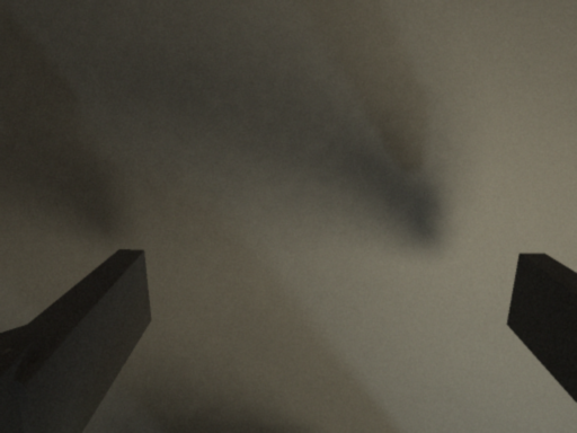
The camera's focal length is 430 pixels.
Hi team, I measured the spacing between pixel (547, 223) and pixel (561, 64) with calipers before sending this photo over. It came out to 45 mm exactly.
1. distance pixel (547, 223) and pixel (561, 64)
45 mm
